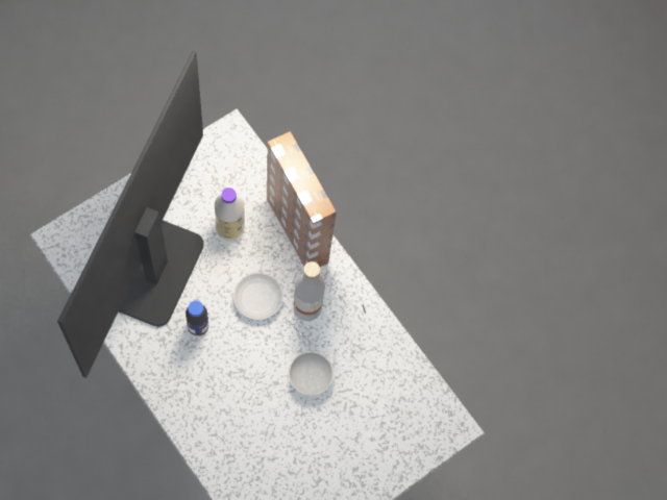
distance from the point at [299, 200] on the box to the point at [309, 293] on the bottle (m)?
Roughly 0.19m
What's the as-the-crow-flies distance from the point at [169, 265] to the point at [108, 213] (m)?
Roughly 0.18m
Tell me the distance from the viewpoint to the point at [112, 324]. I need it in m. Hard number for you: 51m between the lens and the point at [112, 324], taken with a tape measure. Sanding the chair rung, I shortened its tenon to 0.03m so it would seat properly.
About 2.57m, going by the photo. Is 51m a typo?
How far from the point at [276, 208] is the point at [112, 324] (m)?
Roughly 0.43m
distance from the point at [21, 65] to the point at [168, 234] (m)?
Roughly 1.17m
